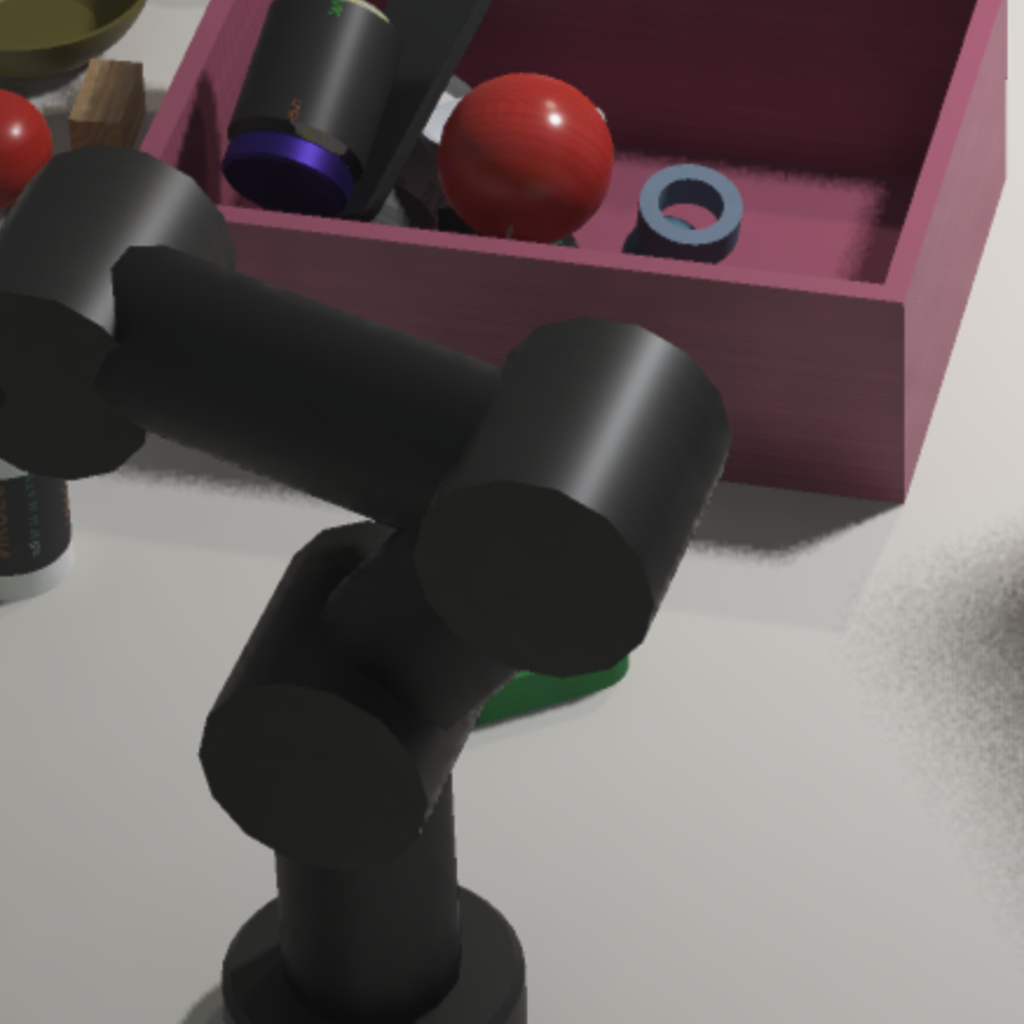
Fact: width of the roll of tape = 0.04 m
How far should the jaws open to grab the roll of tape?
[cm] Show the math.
Real size ≈ 4.0 cm (given)
Answer: 4.0 cm
